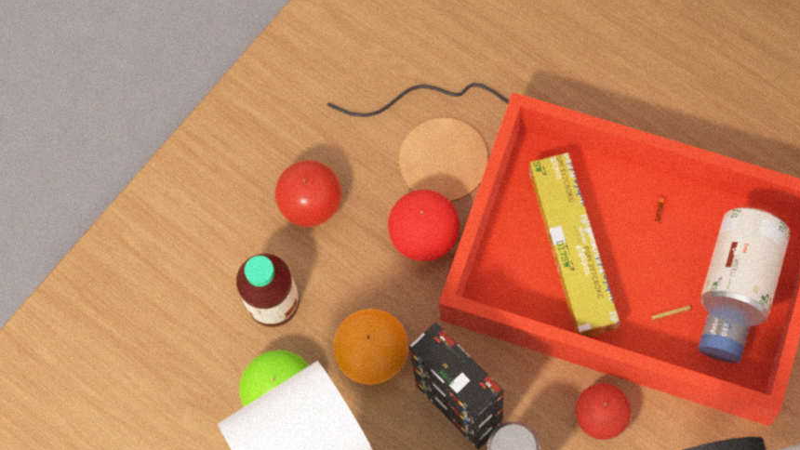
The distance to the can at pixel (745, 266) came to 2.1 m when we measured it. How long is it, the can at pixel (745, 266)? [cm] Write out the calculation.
Distance from the camera ≈ 210.0 cm (given)
Endpoints: (730, 322), (762, 209)
Size in the image = √((762 − 730)² + (322 − 209)²) = 117 px
Focal length ≈ 1680 px
Real size = distance from the camera × size in the image / focal length = 210.0 × 117 / 1680 = 14.6 cm
